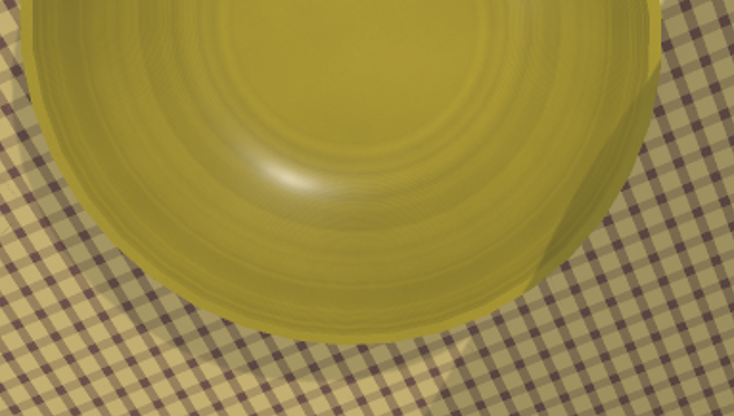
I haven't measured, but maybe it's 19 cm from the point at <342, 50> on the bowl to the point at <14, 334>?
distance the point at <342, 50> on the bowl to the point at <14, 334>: 14 cm
